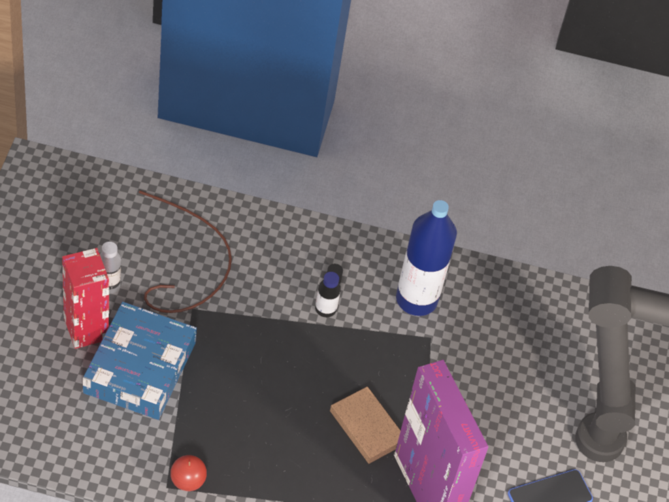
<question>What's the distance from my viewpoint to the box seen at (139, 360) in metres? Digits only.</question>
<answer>3.42</answer>
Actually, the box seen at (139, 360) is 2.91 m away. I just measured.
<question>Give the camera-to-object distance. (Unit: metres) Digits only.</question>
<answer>2.91</answer>
